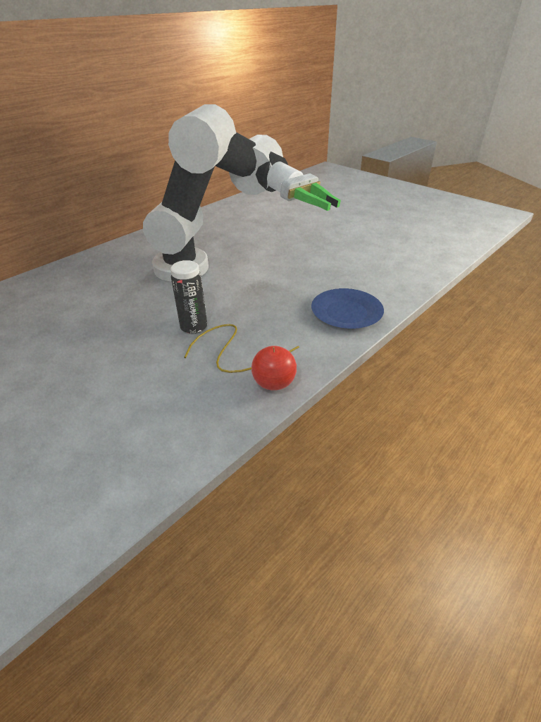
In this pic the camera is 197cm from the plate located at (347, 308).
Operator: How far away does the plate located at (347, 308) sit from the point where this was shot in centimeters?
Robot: 197cm
